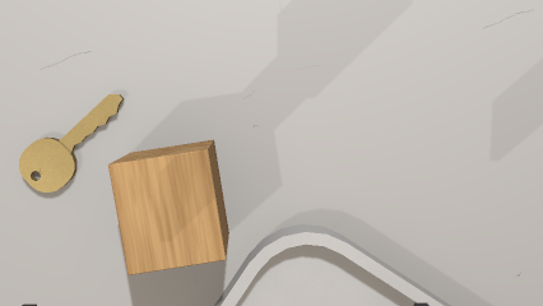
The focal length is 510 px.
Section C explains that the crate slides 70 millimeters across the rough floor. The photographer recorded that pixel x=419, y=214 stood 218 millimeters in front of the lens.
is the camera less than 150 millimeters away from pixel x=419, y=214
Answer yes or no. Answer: No
